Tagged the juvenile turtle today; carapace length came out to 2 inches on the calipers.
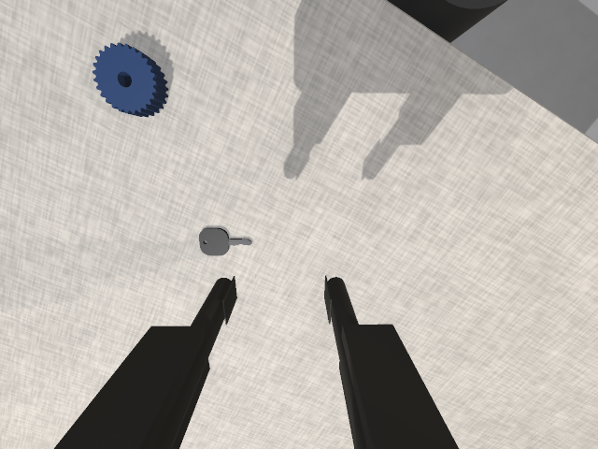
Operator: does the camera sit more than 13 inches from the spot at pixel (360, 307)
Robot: no
